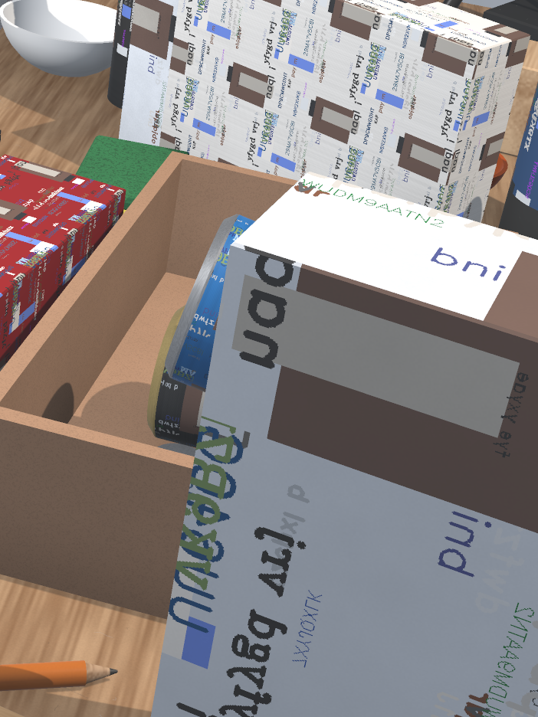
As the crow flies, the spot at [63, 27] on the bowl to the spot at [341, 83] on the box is 40 cm.
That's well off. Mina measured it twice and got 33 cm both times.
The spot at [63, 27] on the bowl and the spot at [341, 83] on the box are 33 cm apart.
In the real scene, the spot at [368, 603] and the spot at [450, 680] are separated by 3 cm, point to point.
